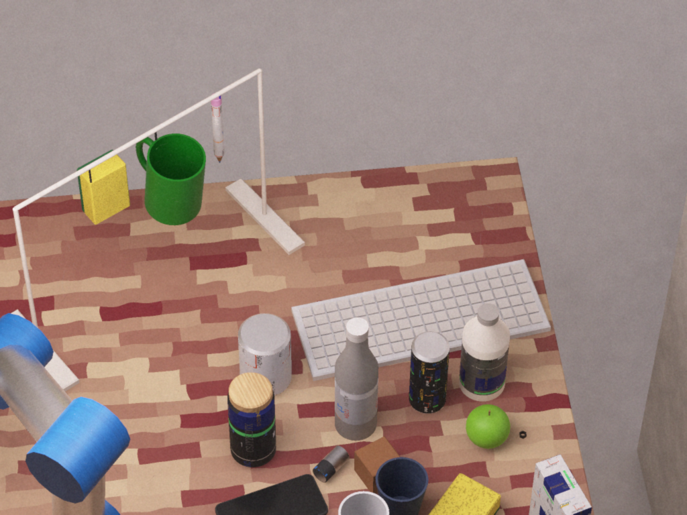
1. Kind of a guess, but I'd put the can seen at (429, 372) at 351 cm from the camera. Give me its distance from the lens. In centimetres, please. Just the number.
315
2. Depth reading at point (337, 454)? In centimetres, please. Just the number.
316
